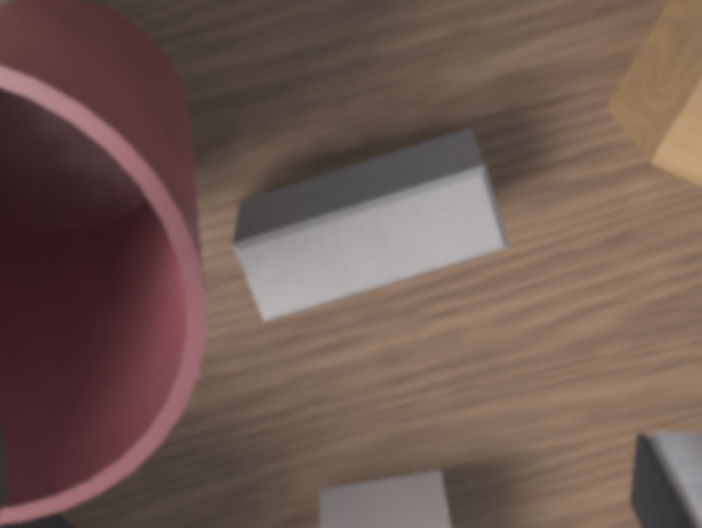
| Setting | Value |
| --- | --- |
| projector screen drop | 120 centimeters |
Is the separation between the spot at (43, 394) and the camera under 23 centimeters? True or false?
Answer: true
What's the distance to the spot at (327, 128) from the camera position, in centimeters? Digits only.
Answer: 24
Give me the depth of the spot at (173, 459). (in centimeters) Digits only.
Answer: 28
